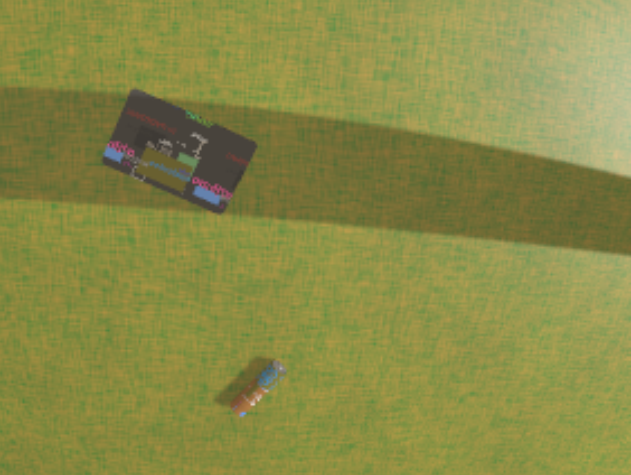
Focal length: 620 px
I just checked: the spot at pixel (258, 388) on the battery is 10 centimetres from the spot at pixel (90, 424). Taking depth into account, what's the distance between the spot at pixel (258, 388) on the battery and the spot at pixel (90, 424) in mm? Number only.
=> 100
